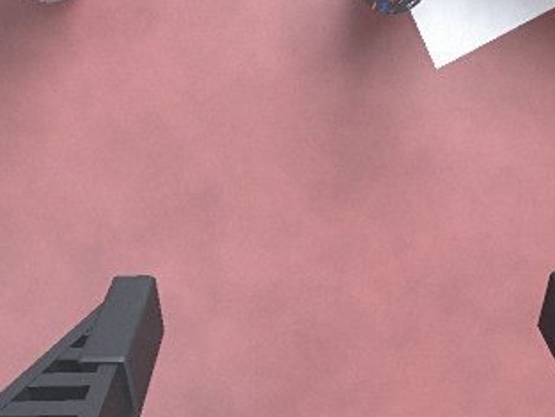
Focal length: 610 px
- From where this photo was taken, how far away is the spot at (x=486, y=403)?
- 46 cm, roughly.
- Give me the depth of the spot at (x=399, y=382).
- It's 46.3 cm away.
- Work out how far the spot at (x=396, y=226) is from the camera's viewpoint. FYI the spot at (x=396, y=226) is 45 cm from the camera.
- It's 45 cm, as stated.
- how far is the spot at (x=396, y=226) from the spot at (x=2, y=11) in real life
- Straight line: 31.3 cm.
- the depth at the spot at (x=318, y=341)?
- 46.7 cm from the camera.
